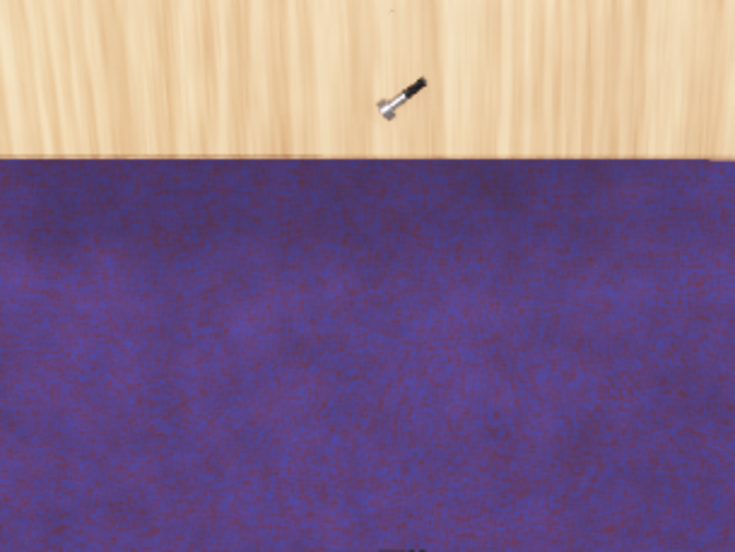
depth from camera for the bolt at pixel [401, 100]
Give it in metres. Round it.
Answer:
0.44
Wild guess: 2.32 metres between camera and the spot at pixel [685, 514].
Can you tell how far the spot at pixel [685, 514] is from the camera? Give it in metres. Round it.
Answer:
1.28
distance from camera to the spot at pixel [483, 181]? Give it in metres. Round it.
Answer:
1.21
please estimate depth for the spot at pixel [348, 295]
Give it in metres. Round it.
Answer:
1.25
